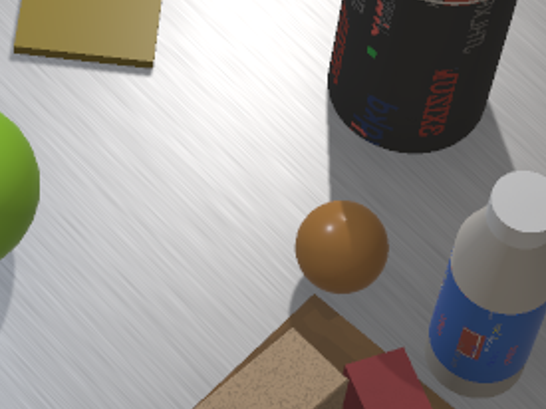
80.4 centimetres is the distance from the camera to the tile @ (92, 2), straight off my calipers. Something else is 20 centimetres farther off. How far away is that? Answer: 100.4 centimetres.
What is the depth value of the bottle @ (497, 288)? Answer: 68.1 centimetres.
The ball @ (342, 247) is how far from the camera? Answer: 72.9 centimetres.
